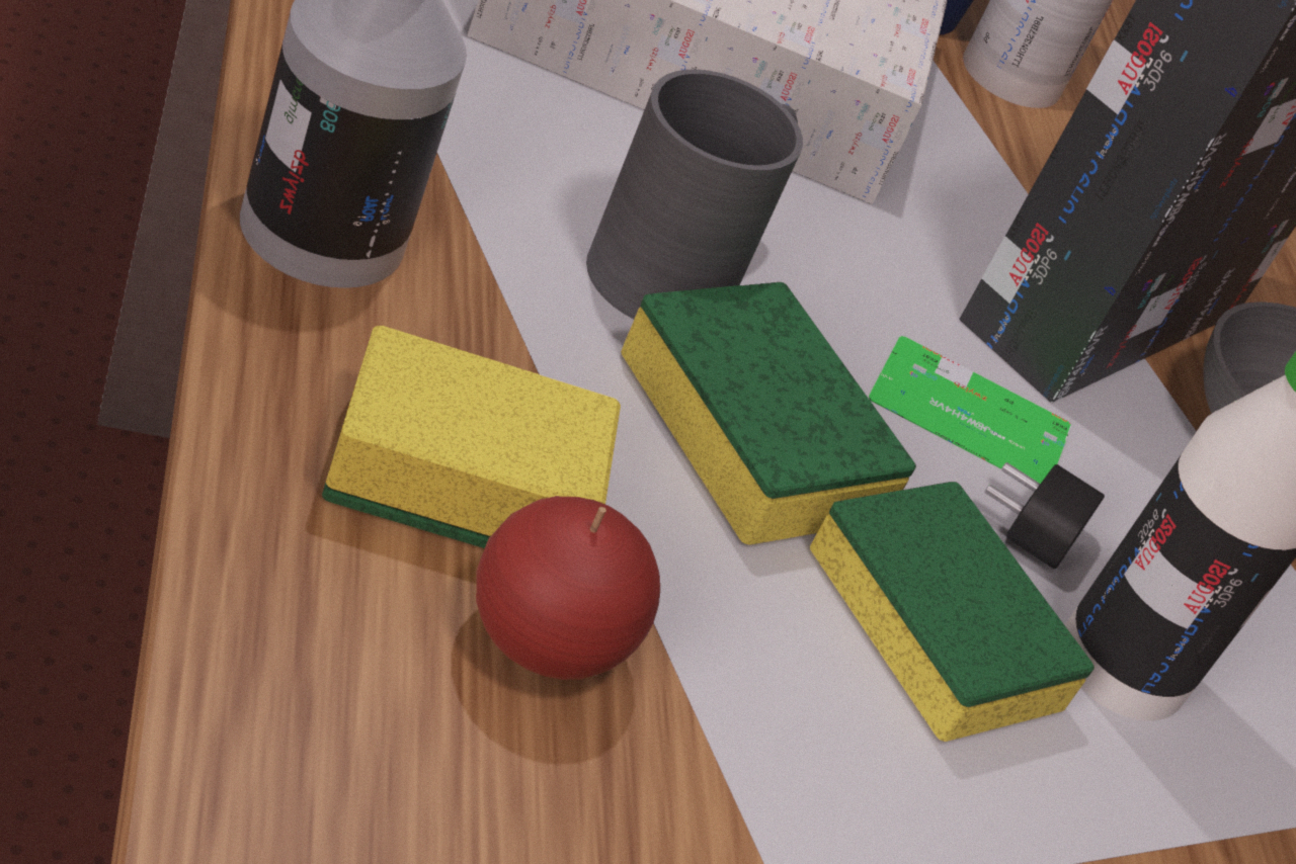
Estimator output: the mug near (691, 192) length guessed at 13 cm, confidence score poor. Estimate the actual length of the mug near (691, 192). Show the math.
Distance ≈ 89.9 cm
Endpoints: (657, 292), (742, 80)
Size in the image = √((742 − 657)² + (292 − 80)²) = 228 px
Focal length ≈ 2150 px
Real size = distance × size in the image ÷ focal length = 89.9 × 228 ÷ 2150 = 9.5 cm
